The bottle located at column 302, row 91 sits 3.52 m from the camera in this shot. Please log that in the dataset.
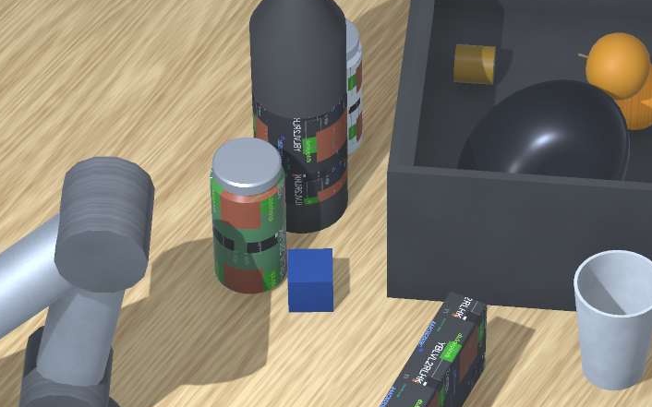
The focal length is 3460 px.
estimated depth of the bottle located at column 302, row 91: 3.52 m
